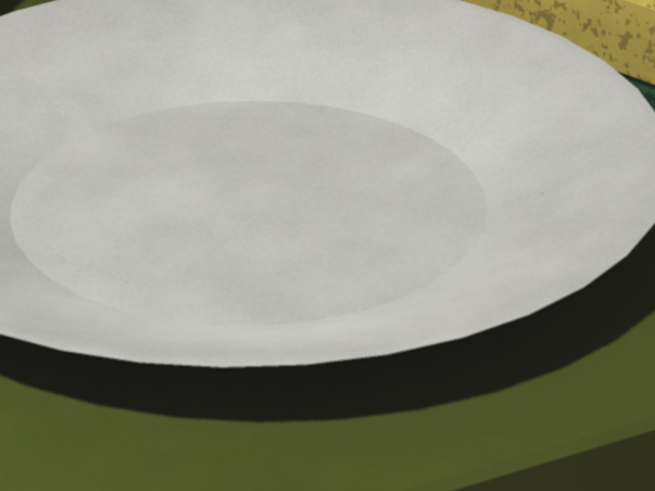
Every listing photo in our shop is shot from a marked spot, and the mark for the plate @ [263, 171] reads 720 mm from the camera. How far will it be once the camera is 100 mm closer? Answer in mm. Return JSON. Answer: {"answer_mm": 620}
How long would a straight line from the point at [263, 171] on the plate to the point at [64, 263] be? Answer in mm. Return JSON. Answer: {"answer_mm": 62}
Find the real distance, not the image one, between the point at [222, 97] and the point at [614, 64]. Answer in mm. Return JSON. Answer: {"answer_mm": 97}
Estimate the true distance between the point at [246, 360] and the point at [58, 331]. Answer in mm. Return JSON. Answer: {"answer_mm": 42}
